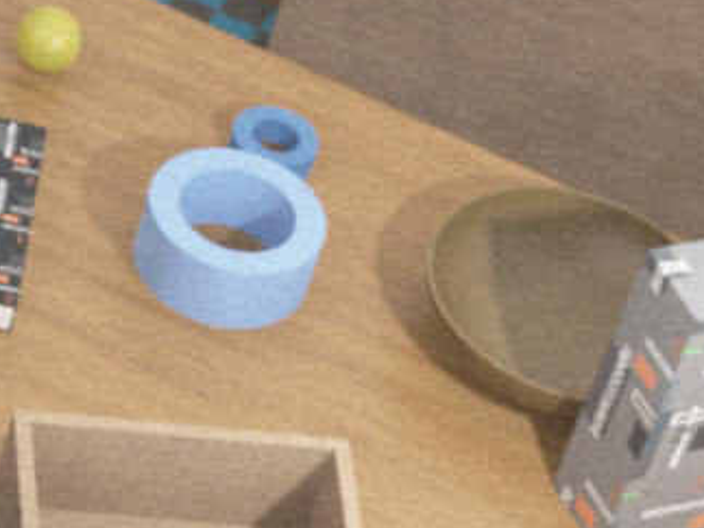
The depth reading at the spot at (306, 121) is 2.64 m.
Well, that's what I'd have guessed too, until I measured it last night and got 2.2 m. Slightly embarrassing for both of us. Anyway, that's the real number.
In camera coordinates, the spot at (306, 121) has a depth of 2.2 m.
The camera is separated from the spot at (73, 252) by 2.1 m.
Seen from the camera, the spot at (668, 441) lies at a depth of 1.99 m.
